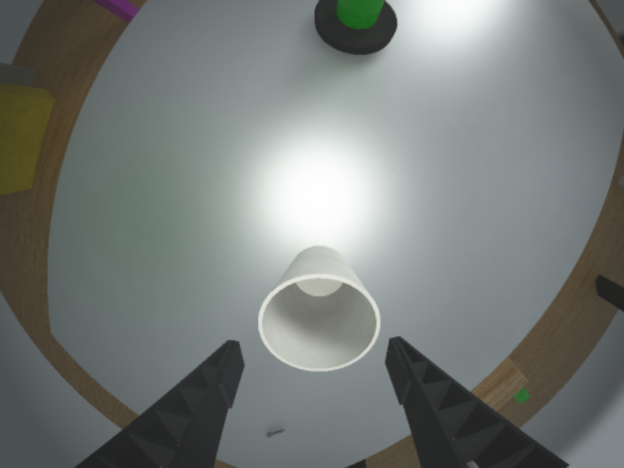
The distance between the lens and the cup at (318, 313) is 24.7 cm.
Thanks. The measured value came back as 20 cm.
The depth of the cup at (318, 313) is 20 cm.
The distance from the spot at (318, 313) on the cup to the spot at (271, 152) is 14.1 cm.
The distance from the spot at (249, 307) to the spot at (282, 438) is 26.7 cm.
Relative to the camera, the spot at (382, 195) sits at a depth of 20.2 cm.
